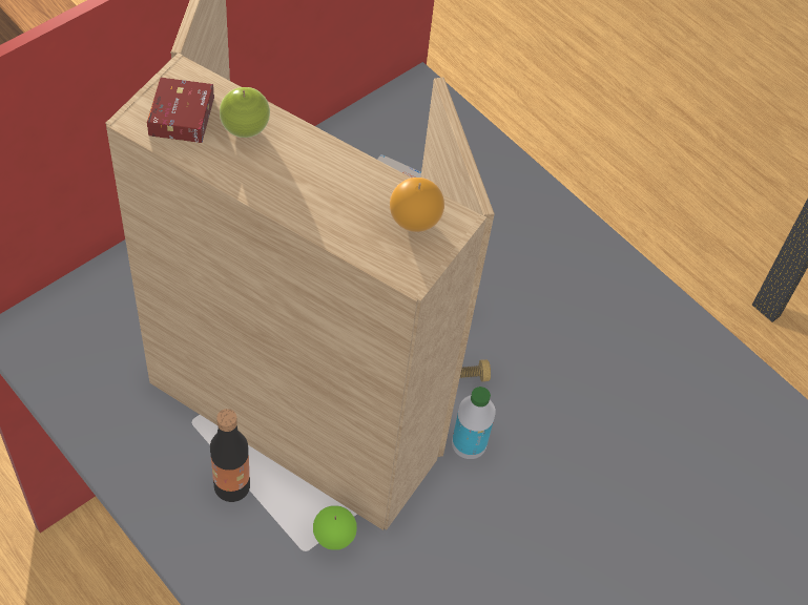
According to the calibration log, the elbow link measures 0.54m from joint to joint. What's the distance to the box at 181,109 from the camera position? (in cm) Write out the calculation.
Physical size ≈ 7.7 cm
Edges: (151, 106), (209, 113)
Size in pixels = √((209 − 151)² + (113 − 106)²) = 58 px
Focal length ≈ 1340 px
Distance = focal length × physical size ÷ size in pixels = 1340 × 7.7 ÷ 58 = 177.9 cm
